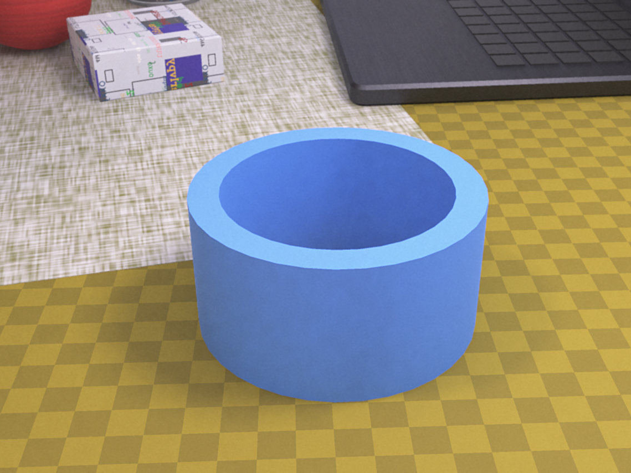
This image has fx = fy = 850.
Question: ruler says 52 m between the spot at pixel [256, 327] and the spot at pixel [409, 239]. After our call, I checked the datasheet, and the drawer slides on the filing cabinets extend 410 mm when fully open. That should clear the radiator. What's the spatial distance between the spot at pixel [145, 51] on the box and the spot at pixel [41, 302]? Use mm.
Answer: Roughly 201 mm.

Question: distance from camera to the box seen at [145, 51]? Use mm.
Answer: The box seen at [145, 51] sits about 461 mm away.

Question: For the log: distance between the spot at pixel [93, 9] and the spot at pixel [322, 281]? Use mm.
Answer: It's about 453 mm.

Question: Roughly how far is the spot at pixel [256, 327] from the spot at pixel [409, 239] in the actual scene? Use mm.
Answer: 52 m can't be right. It looks like about 52 mm.

